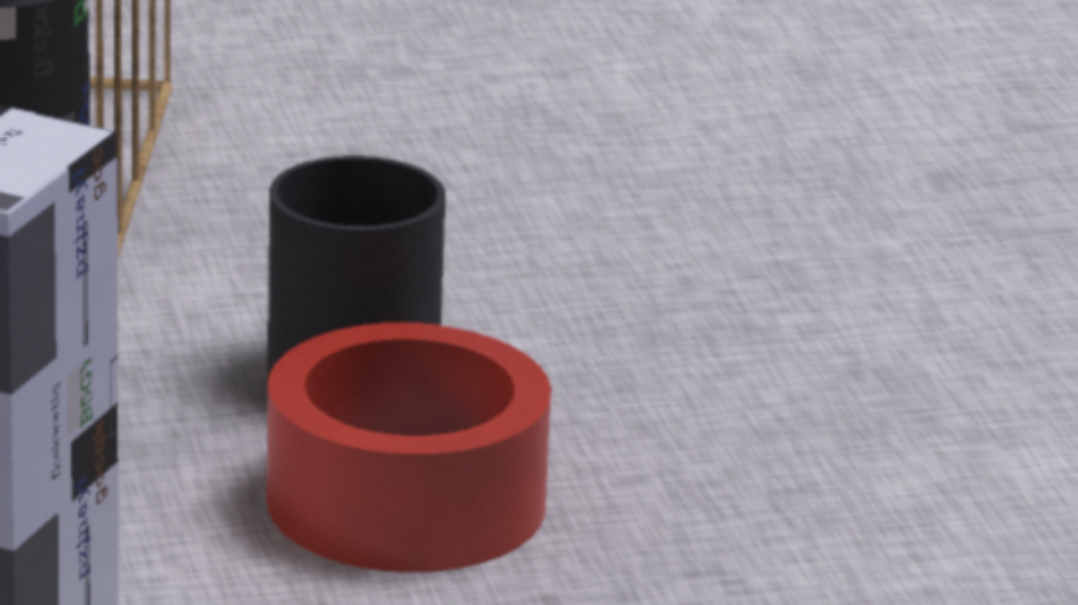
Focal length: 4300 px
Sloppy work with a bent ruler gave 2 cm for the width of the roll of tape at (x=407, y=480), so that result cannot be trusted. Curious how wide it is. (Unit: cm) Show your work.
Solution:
Distance from the camera: about 153.9 cm
Endpoints: (268, 447), (546, 447)
Span in pixels = 546 - 268 = 278 px
Physical span = distance from the camera * span in pixels / focal length = 153.9 * 278 / 4300 = 9.9 cm
